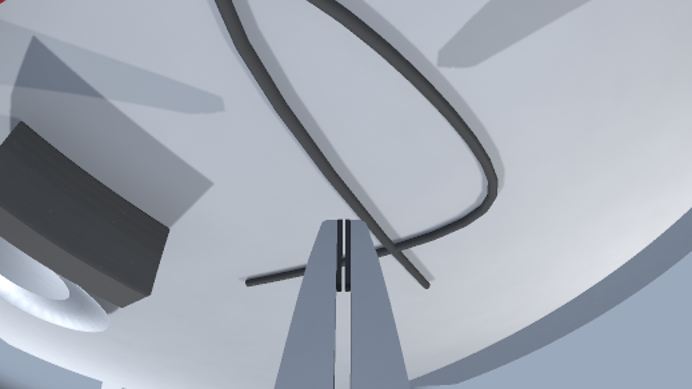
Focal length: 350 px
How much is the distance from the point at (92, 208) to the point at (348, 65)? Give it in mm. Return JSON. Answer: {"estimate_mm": 153}
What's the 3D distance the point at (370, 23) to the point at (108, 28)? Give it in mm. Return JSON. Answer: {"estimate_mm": 103}
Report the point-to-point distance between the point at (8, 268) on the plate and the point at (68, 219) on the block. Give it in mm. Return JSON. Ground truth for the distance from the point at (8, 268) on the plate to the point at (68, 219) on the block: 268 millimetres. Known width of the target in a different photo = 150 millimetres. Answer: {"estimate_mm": 268}
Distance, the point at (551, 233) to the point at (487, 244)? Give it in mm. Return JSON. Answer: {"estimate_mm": 53}
